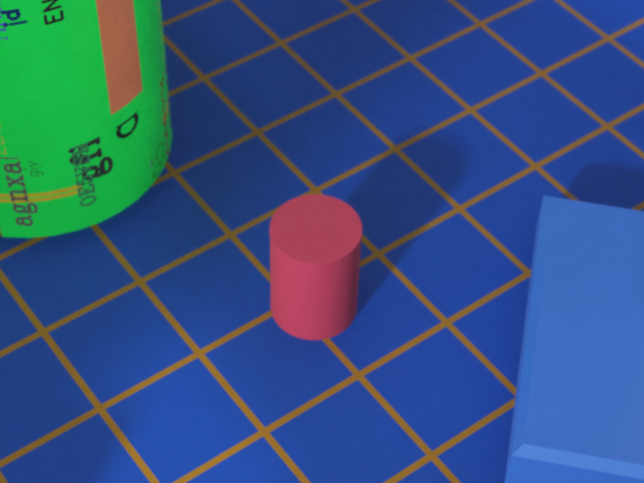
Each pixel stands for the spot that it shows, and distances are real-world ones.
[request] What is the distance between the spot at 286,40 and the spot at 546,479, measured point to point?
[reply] Around 15.5 cm
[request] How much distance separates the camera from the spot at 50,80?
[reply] Around 27.6 cm
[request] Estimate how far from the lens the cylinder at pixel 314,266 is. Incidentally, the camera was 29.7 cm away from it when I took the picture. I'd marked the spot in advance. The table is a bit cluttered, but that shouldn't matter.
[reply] 29.7 cm
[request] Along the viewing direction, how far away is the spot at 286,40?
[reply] Around 39.1 cm
